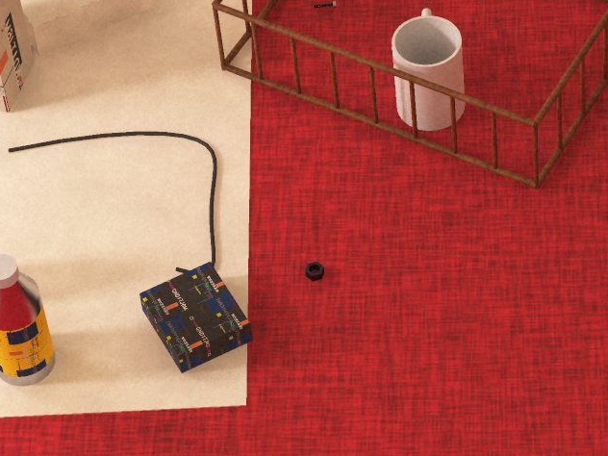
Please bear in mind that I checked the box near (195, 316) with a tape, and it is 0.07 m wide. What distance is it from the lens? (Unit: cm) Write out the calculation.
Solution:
True size ≈ 7.0 cm (given)
Endpoints: (158, 334), (234, 299)
Size in pixels = √((234 - 158)² + (334 - 299)²) = 84 px
Focal length ≈ 2810 px
Depth = focal length × true size / size in pixels = 2810 × 7.0 / 84 = 234.2 cm
